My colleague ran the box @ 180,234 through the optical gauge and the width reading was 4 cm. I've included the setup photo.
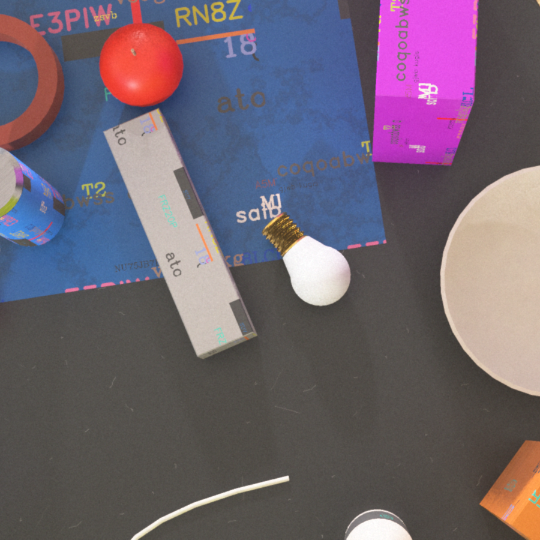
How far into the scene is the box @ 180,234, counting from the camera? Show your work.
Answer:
True size ≈ 4.0 cm, as given
Edge pixels: (151, 245), (209, 221)
Apparent size = √((209 − 151)² + (245 − 221)²) = 63 px
Focal length ≈ 1290 px
Depth = focal length × true size ÷ apparent size = 1290 × 4.0 ÷ 63 = 81.9 cm
